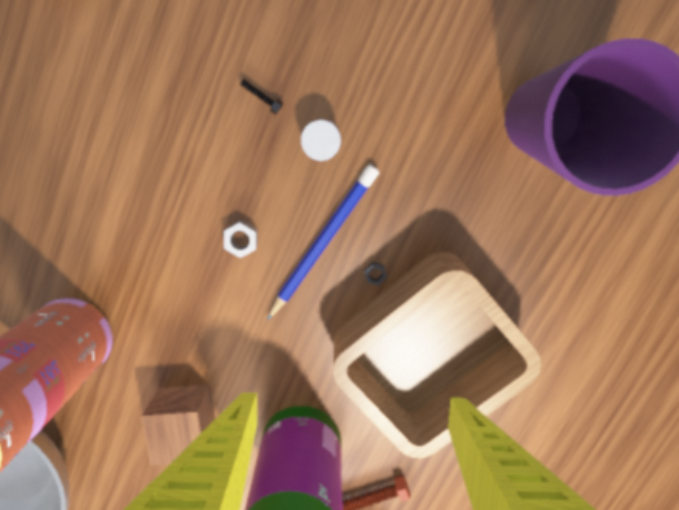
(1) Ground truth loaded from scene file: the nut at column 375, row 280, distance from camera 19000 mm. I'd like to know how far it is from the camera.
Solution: That 19000 mm doesn't fit this picture. I'd estimate 354 mm.
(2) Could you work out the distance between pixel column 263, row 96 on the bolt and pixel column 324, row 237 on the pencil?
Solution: 92 mm
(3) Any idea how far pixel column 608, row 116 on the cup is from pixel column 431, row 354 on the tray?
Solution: 179 mm
